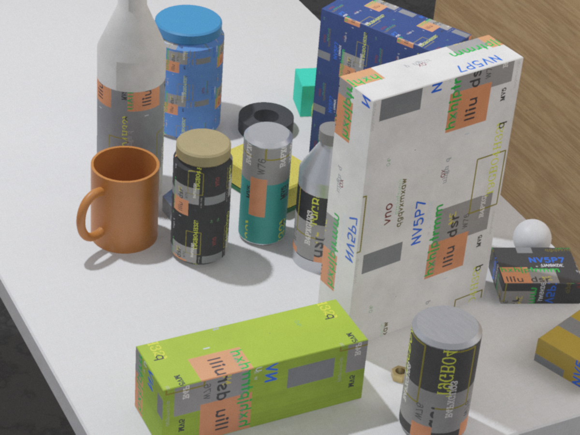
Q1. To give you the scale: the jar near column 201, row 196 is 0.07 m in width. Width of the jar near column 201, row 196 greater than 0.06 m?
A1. yes

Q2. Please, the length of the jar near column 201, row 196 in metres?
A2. 0.17 m

